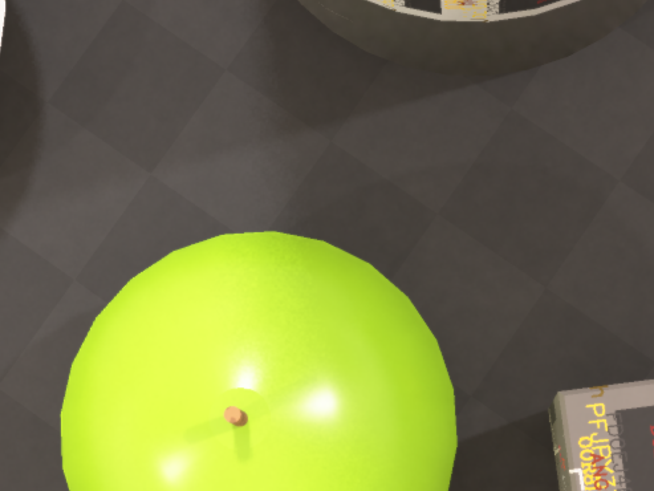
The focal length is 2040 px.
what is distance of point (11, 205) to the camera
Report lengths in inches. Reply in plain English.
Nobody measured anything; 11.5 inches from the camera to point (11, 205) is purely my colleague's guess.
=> The depth is 14.9 inches.
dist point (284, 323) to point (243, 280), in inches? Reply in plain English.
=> Around 0.4 inches.
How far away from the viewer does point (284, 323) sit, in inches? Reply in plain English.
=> Roughly 12.3 inches.
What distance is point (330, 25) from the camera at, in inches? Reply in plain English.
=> Close to 14.7 inches.
